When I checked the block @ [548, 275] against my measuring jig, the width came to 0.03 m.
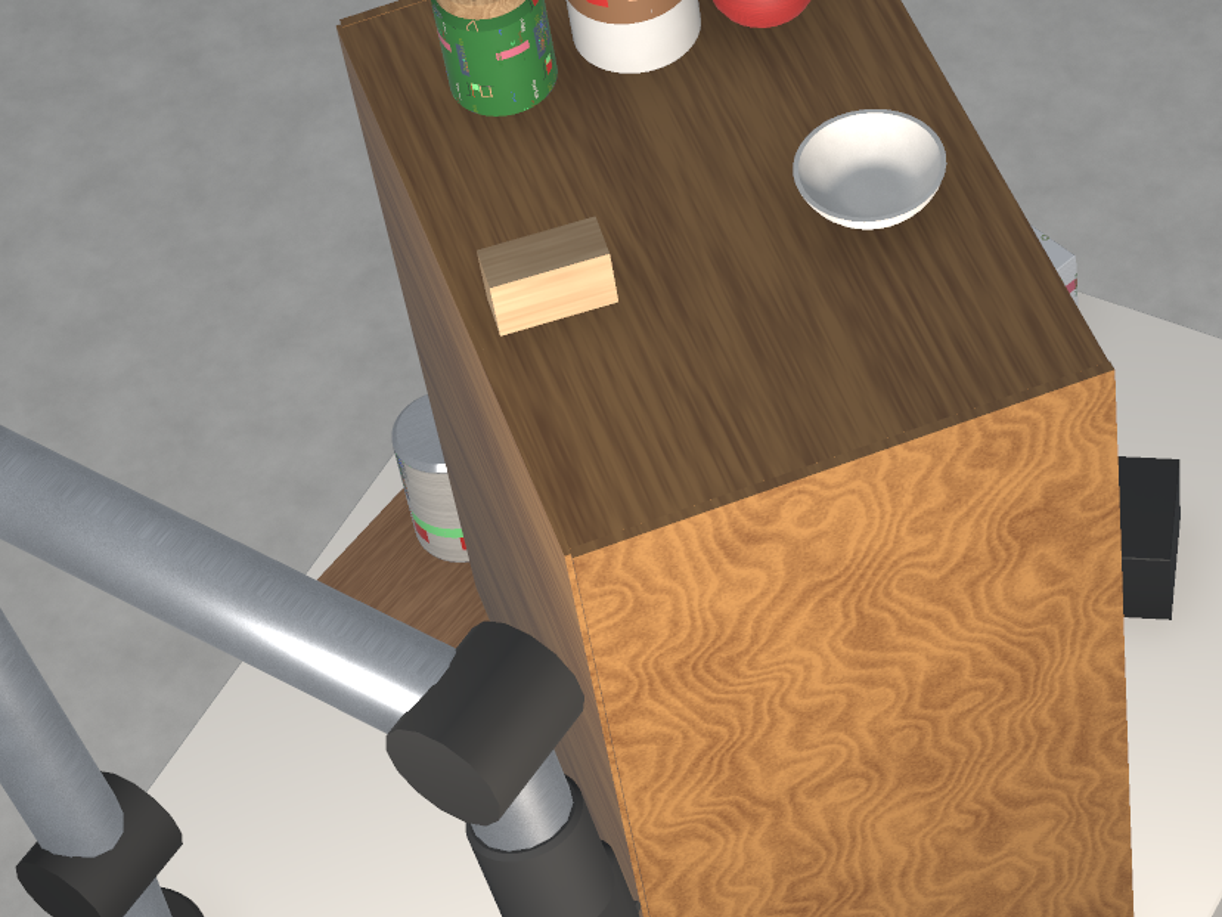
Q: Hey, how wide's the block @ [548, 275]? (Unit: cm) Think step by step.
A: Physical size ≈ 3.0 cm (as stated)
There's nothing to calculate: the width is 3.0 cm.
